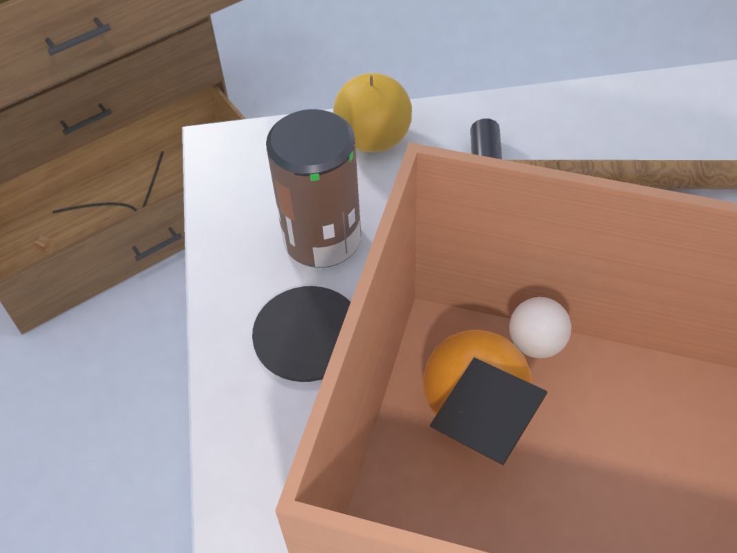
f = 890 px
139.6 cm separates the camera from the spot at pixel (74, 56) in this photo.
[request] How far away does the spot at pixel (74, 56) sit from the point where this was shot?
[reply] That's 139.6 cm.
